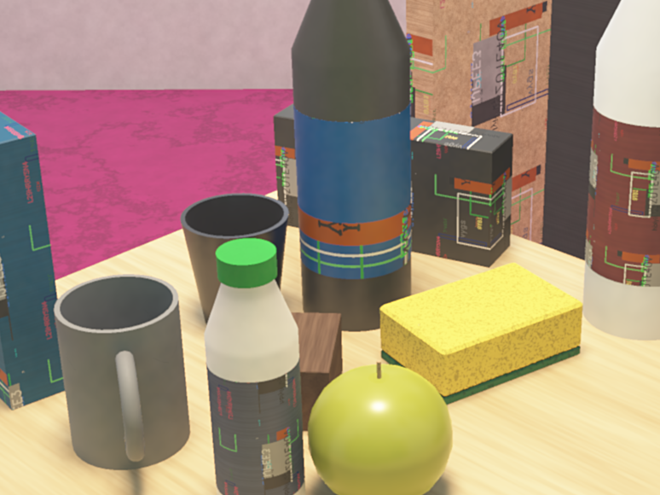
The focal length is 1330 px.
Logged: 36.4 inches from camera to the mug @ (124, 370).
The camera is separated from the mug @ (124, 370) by 36.4 inches.
